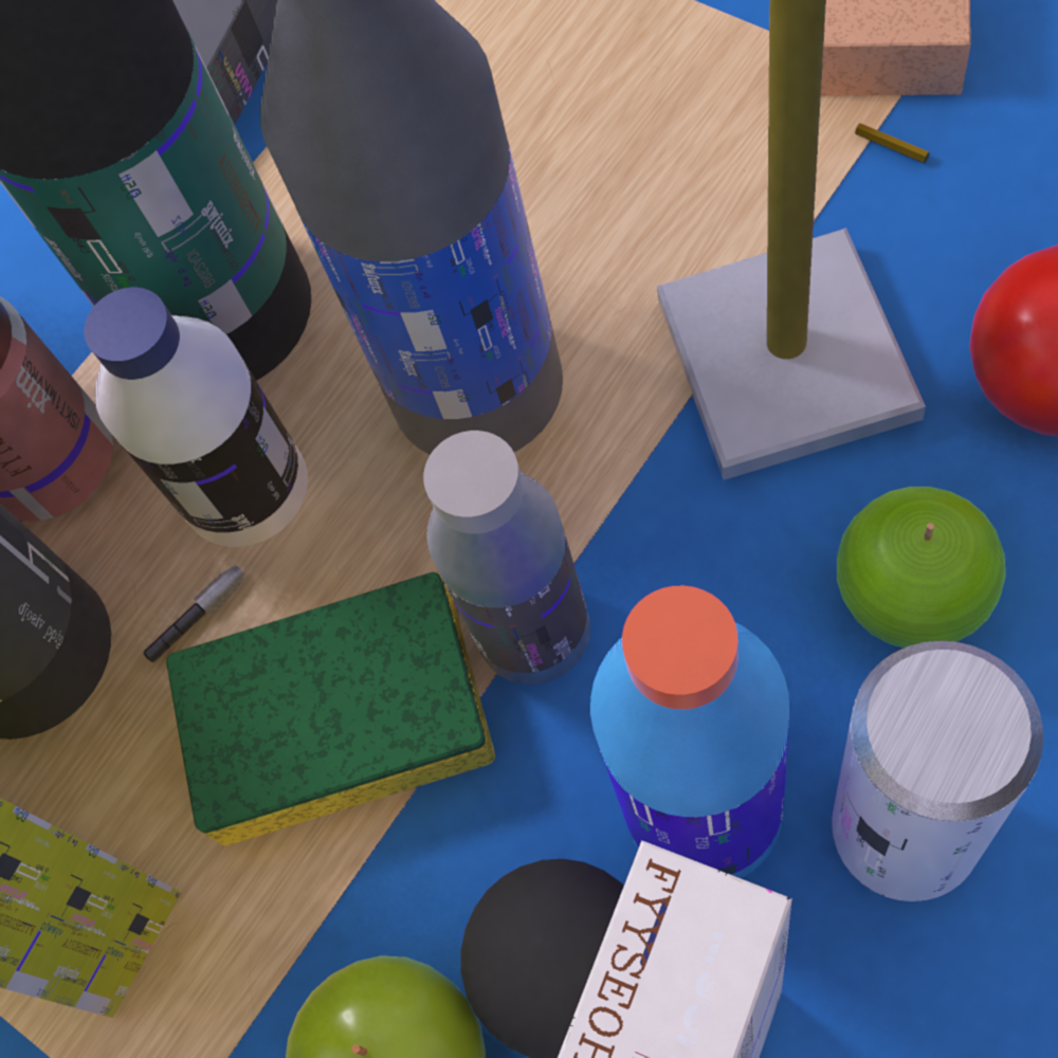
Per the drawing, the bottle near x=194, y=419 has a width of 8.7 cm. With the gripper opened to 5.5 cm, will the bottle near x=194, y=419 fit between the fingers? nope
